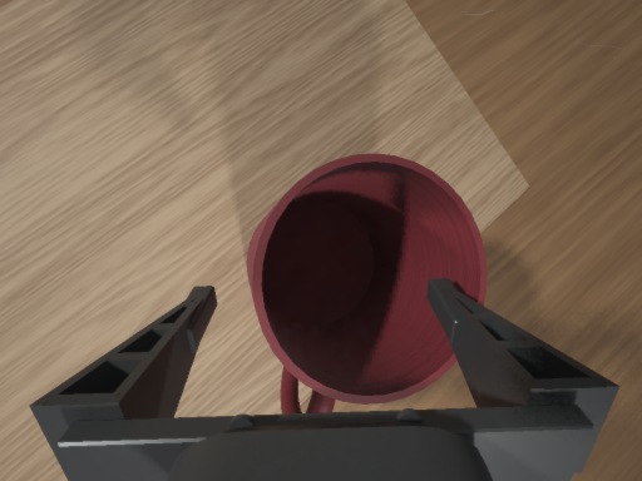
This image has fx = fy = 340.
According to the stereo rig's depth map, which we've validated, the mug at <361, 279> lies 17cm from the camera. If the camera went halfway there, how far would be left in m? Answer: 0.085 m
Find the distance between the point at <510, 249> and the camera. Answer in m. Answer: 0.195 m
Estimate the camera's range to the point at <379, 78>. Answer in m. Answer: 0.177 m
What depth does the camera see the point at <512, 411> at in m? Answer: 0.054 m
